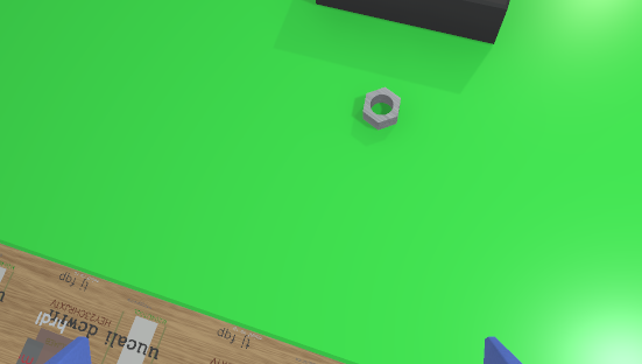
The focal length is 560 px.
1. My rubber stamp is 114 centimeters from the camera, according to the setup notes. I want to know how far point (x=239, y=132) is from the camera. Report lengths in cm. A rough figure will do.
32
